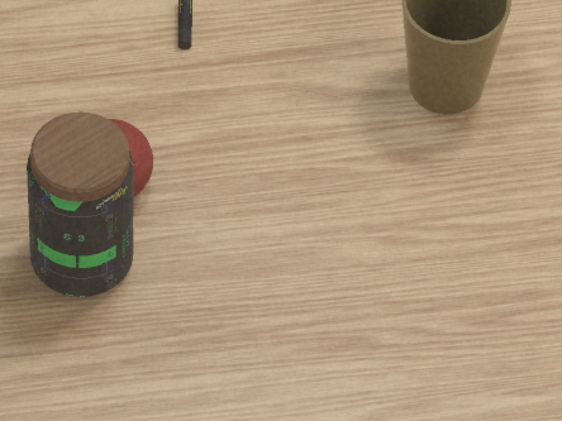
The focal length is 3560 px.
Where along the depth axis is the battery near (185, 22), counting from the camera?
Around 2.62 metres
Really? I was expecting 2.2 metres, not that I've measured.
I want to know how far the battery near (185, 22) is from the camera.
Around 2.62 metres
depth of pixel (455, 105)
Around 2.58 metres
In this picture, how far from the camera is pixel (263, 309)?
Around 2.49 metres
